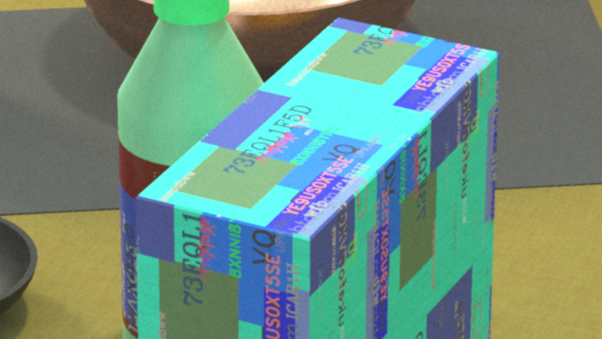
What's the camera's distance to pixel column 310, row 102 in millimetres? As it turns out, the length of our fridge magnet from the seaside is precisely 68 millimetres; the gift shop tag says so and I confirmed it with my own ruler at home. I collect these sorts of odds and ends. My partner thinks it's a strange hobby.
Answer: 1259 millimetres
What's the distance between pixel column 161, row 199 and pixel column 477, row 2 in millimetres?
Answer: 604 millimetres
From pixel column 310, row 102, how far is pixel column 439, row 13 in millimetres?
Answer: 513 millimetres
